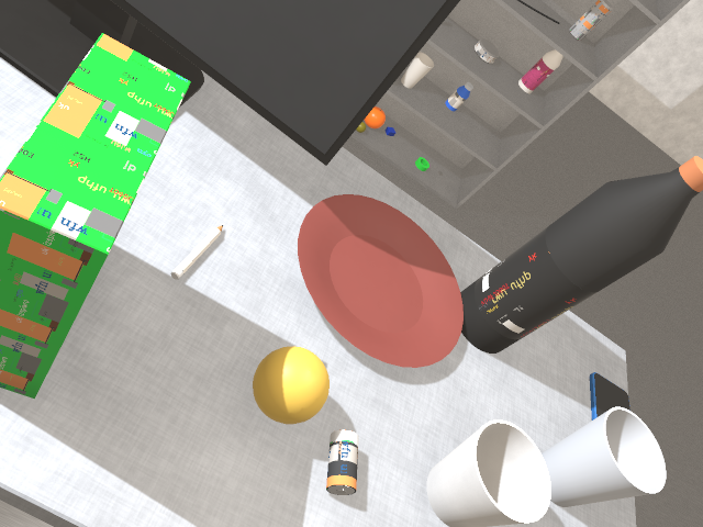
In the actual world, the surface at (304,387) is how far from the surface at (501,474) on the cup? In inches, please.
roughly 9.3 in

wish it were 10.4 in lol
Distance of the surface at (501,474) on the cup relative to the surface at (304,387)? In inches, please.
roughly 9.3 in

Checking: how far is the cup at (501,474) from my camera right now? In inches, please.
roughly 24.5 in

